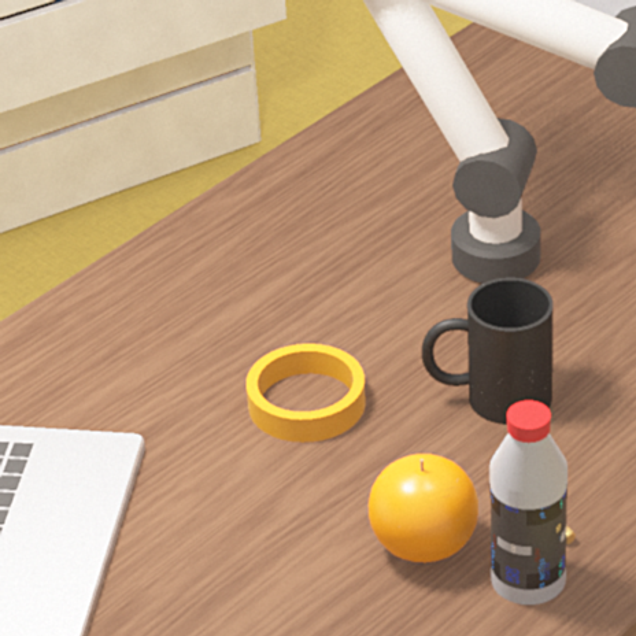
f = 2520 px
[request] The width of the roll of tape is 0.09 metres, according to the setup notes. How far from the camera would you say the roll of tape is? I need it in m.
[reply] 1.93 metres
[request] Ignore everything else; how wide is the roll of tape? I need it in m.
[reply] 0.09 metres
